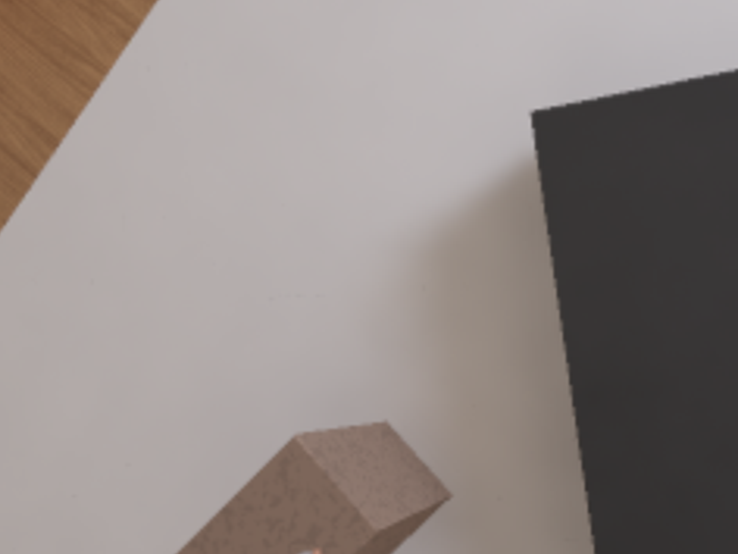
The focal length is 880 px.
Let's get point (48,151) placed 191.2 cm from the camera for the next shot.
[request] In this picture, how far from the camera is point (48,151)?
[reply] 158.3 cm
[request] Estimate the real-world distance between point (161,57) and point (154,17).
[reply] 2.1 cm
